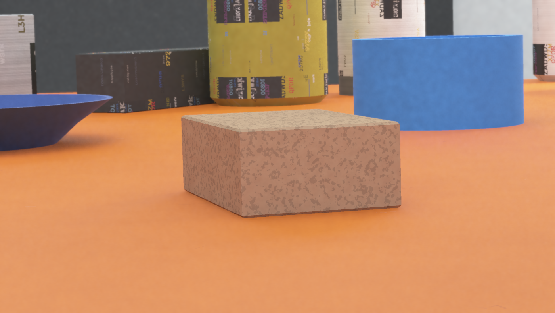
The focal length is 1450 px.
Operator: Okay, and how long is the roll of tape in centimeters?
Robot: 9.2
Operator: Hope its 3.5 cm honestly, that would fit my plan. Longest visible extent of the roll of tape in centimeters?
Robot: 9.2
